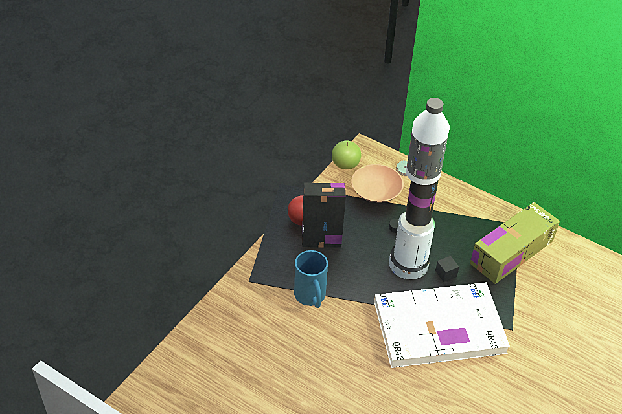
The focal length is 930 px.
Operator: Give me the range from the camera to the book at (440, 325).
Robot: about 1.87 m
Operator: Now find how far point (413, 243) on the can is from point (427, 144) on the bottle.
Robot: about 0.27 m
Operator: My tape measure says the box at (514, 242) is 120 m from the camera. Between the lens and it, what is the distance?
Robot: It looks closer to 1.97 m, so I'd double-check that 120 m.
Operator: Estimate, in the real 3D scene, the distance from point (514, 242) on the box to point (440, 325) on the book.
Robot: about 0.26 m
